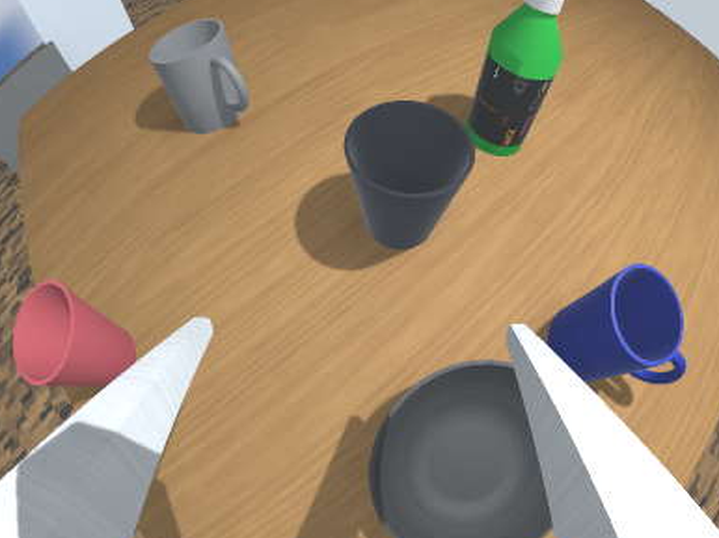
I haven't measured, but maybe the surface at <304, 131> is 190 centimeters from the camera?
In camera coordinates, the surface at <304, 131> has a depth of 34.5 centimeters.
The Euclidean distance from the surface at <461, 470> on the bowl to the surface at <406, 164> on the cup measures 23.7 centimeters.
